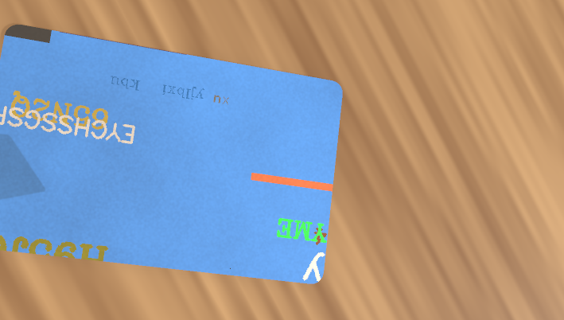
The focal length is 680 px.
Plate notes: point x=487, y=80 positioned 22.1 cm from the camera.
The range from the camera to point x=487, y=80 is 22.1 cm.
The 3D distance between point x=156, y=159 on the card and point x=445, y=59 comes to 9.8 cm.
